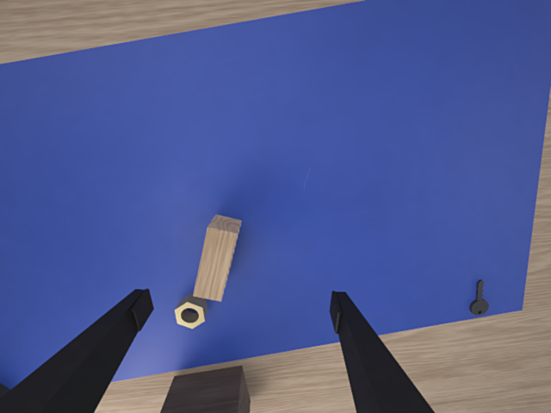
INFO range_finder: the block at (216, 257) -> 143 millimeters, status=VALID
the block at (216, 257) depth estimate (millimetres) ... 143
